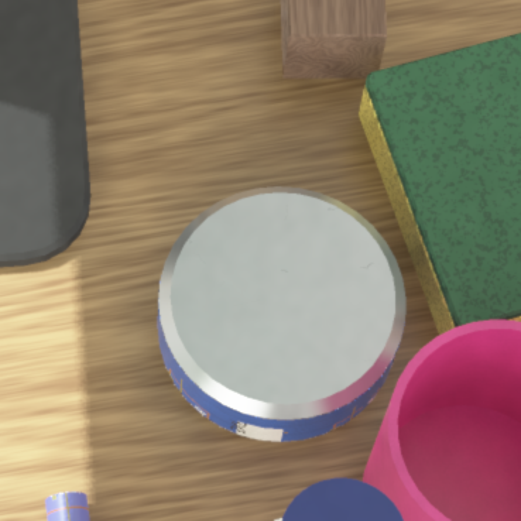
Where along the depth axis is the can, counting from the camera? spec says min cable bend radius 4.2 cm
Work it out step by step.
Real size ≈ 8.4 cm
Endpoints: (158, 314), (404, 314)
Size in pixels = 404 - 158 = 246 px
Focal length ≈ 2090 px
Distance = focal length * real size / size in pixels = 2090 * 8.4 / 246 = 71.4 cm
